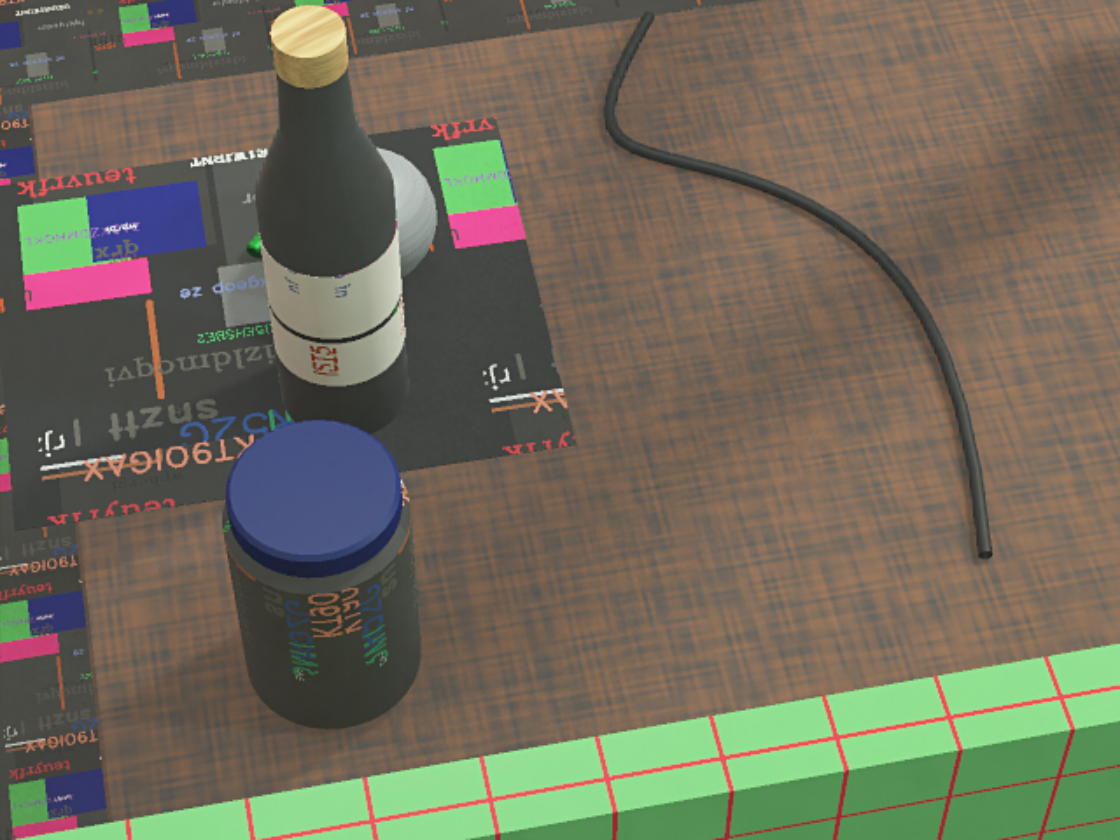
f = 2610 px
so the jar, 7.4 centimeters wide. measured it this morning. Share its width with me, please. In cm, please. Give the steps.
True size ≈ 7.4 cm, as given
Answer: 7.4 cm
